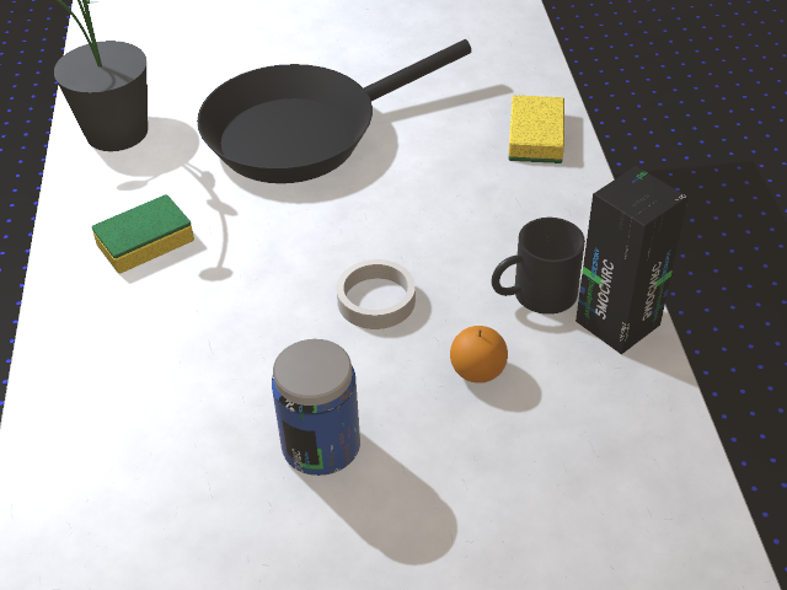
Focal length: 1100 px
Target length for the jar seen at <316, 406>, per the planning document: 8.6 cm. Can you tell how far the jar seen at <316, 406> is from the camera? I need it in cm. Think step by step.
Real size ≈ 14.4 cm
Opposite edges: (310, 339), (320, 475)
Apparent size = √((320 - 310)² + (475 - 339)²) = 136 px
Distance from the camera = focal length × real size / apparent size = 1100 × 14.4 / 136 = 116.5 cm
